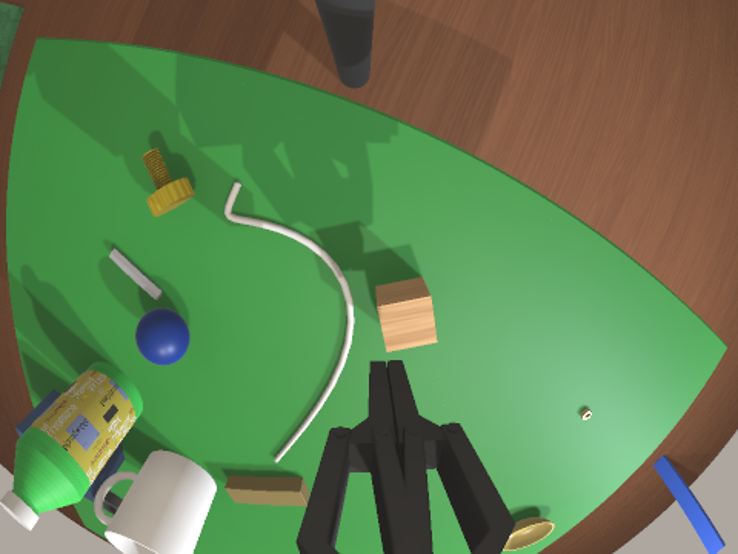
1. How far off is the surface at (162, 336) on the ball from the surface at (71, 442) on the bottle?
approximately 0.121 meters
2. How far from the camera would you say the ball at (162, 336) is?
approximately 0.182 meters
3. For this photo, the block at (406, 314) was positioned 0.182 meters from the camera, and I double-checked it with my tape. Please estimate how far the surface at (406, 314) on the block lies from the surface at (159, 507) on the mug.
approximately 0.278 meters
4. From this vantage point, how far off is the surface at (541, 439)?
approximately 0.264 meters
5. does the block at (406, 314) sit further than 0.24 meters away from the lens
no
